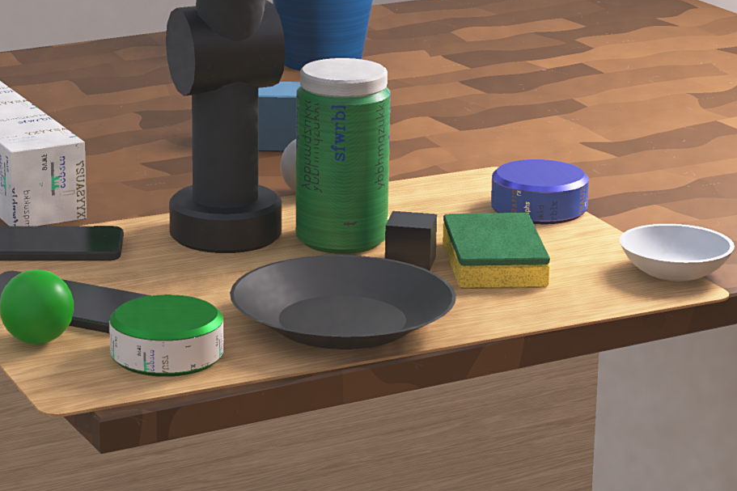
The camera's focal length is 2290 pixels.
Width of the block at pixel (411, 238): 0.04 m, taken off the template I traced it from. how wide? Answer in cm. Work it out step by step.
True size = 4.0 cm (from the question)
There's nothing to calculate: the width is 4.0 cm.
